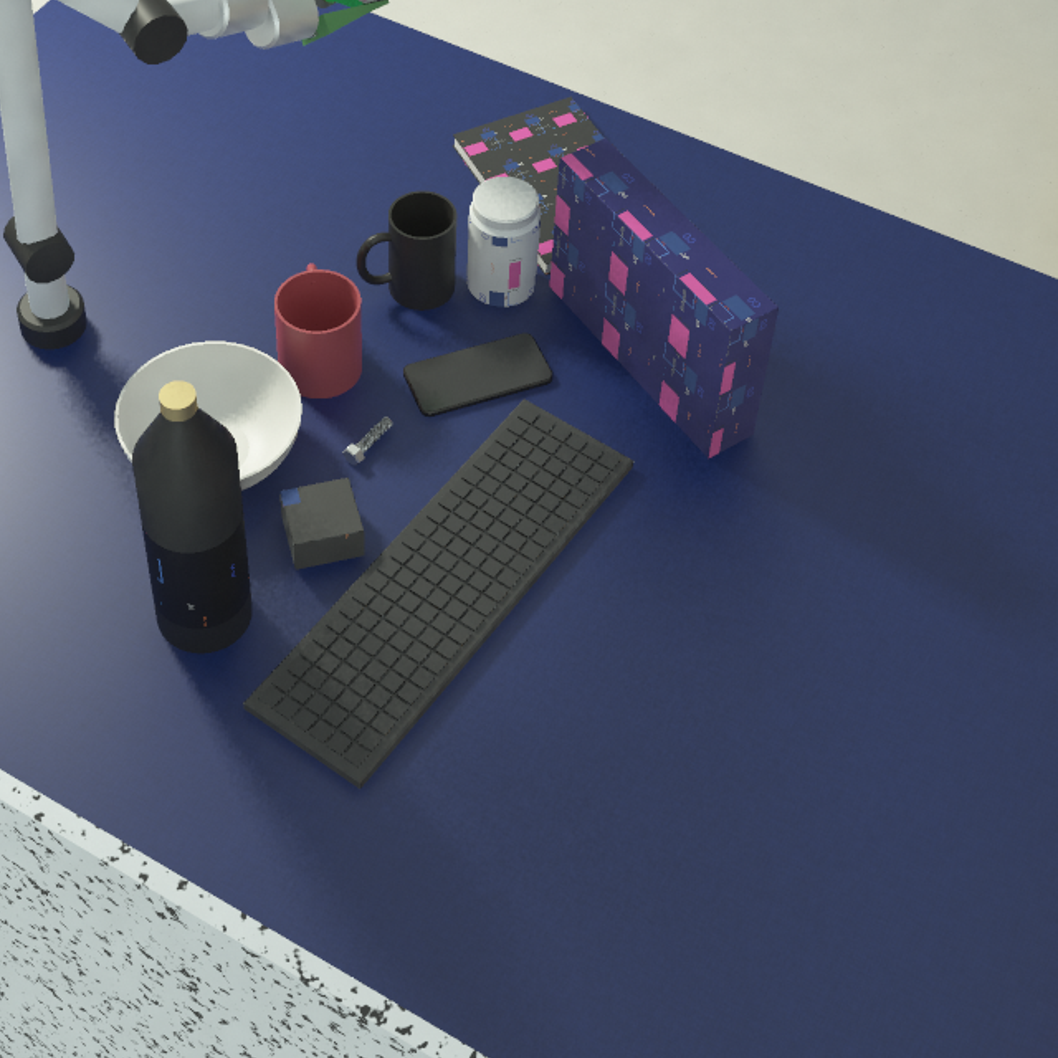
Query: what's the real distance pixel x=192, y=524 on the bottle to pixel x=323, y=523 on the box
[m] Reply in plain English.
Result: I get 0.22 m.
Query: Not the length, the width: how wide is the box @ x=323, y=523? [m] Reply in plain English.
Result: About 0.07 m.
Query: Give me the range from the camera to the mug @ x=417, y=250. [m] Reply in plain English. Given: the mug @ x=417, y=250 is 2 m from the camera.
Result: 2 m from the camera.
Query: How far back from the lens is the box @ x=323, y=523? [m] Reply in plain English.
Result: The depth is 1.82 m.
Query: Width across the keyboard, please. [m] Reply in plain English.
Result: 0.13 m
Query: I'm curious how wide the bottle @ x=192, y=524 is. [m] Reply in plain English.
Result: 0.08 m
